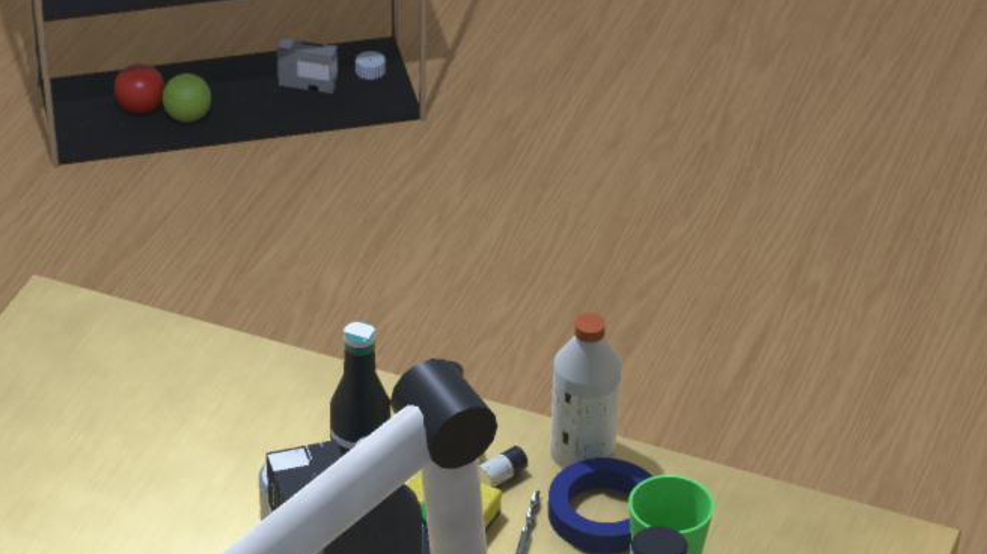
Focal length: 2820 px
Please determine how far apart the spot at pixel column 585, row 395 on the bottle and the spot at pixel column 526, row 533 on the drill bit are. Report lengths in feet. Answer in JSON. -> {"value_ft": 0.5}
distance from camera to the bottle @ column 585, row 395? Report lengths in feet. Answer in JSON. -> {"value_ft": 9.2}
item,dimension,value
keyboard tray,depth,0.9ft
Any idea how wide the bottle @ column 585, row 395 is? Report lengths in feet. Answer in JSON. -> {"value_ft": 0.2}
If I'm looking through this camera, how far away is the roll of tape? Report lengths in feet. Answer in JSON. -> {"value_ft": 9.3}
